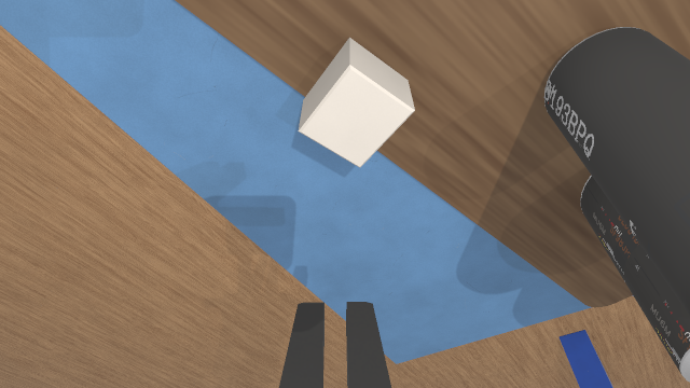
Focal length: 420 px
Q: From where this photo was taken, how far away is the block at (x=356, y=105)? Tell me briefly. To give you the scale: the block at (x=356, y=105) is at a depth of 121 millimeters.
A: Using the given value, 121 millimeters.
